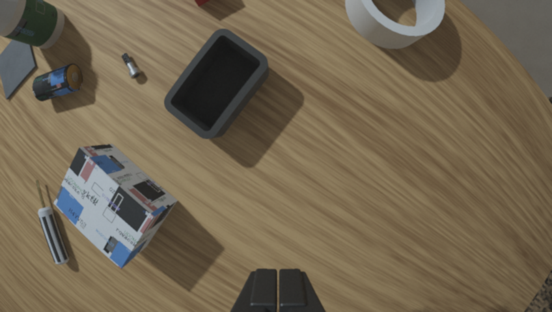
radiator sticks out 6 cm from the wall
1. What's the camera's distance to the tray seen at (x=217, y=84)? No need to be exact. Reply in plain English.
Around 28 cm.
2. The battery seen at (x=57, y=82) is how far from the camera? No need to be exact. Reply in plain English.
The depth is 25 cm.
